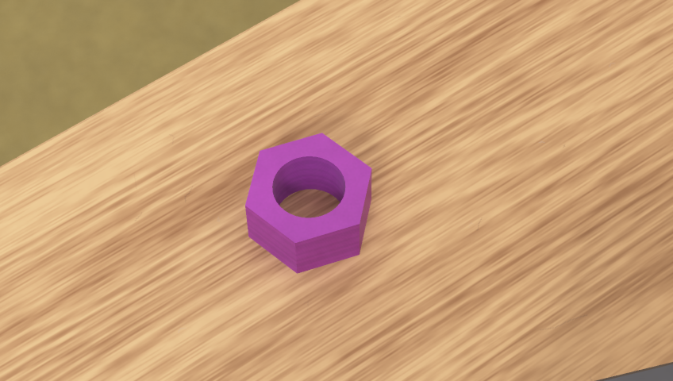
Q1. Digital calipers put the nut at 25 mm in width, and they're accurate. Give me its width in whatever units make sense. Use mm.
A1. 25 millimeters, as you mentioned.

